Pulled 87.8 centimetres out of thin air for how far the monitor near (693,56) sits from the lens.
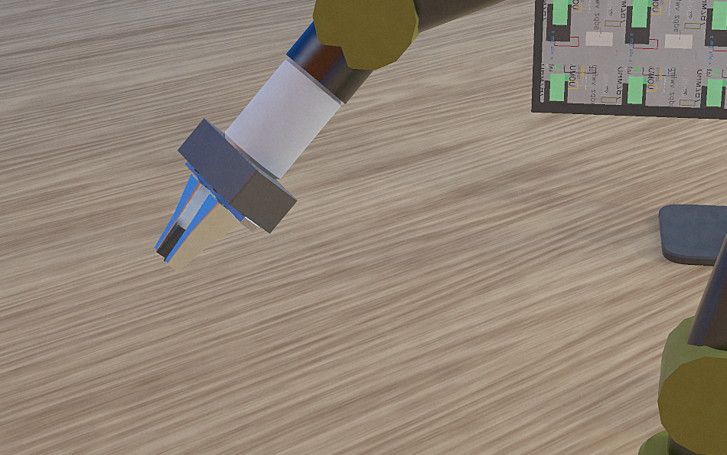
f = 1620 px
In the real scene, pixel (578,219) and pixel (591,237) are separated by 5.8 centimetres, point to point.
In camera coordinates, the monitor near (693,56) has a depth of 165.9 centimetres.
